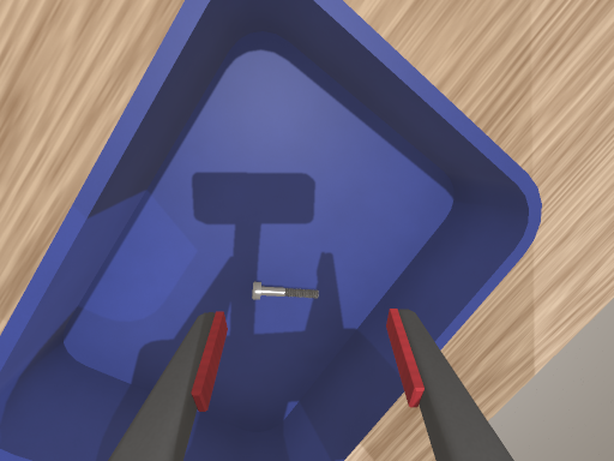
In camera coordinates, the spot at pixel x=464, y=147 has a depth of 0.143 meters.
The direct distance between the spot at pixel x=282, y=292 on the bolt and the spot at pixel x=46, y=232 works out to 0.147 meters.
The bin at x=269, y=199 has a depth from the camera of 0.192 meters.
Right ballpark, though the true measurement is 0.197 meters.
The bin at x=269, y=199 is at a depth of 0.197 meters.
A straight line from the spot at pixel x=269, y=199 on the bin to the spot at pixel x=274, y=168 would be 0.02 meters long.
